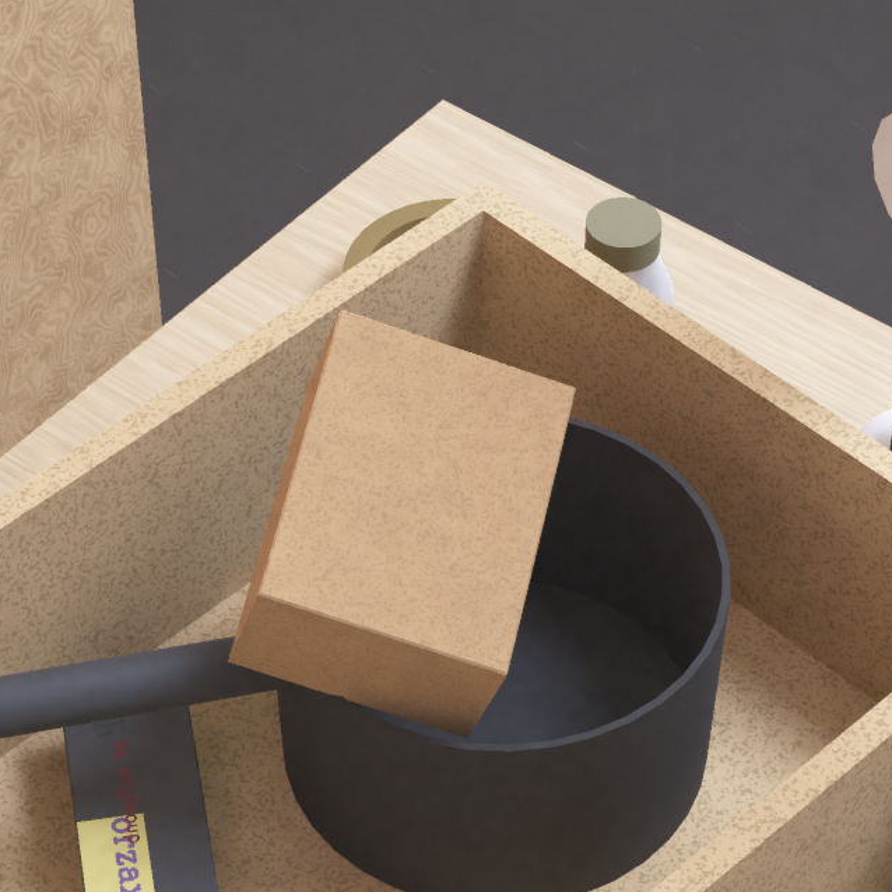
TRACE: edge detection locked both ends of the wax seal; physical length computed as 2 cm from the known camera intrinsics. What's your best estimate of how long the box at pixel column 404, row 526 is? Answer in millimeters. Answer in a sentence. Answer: The longest visible dimension of the box at pixel column 404, row 526 is 131 mm.
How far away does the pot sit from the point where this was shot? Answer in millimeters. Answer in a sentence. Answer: Seen from the camera, the pot lies at a depth of 1145 mm.
